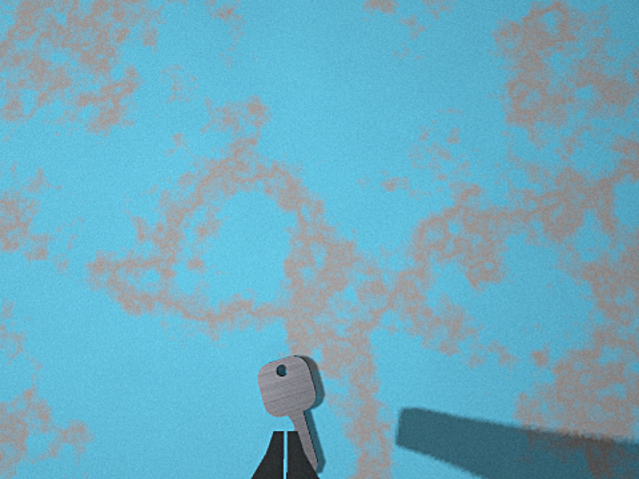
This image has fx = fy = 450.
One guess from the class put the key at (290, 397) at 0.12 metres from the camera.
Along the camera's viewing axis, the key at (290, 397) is 0.15 metres out.
